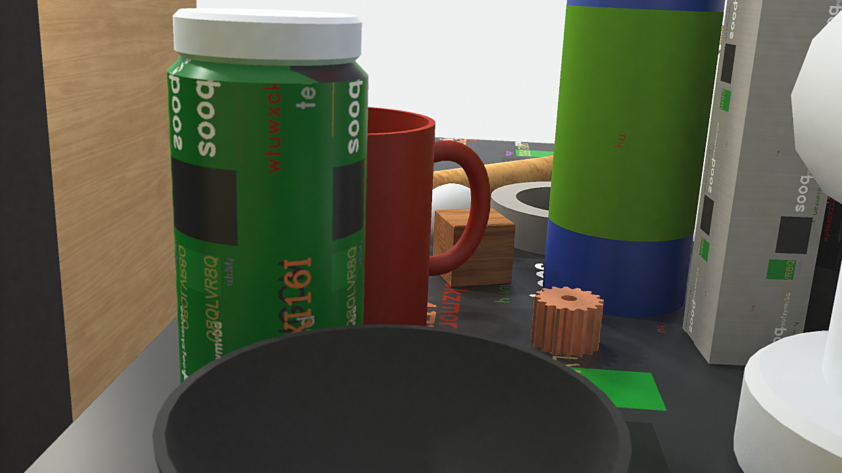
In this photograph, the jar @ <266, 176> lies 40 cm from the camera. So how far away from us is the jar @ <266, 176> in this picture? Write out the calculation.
Distance from the camera ≈ 40.0 cm, as given
Answer: 40.0 cm
